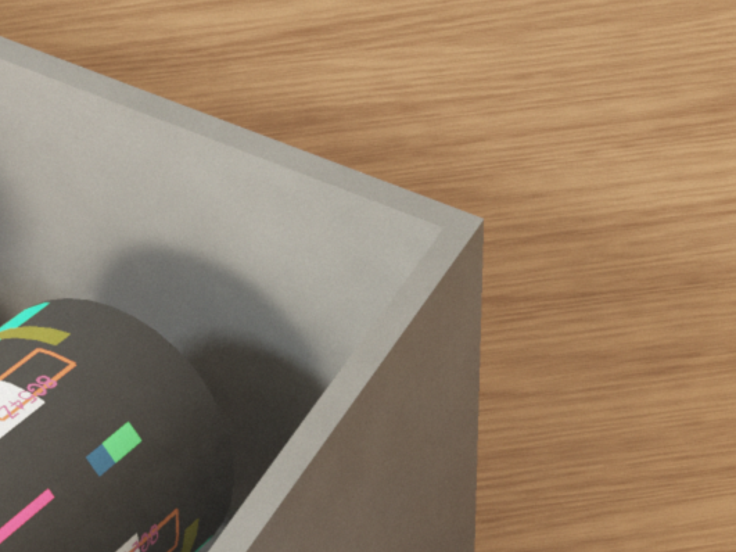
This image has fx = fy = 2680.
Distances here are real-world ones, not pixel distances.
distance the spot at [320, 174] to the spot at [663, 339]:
8.7 inches
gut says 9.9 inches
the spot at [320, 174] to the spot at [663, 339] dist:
8.7 inches
